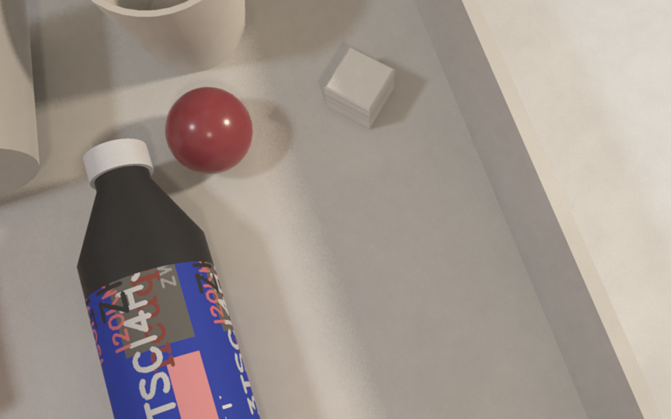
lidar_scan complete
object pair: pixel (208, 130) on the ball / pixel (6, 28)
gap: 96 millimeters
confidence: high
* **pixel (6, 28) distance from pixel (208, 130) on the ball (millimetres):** 96
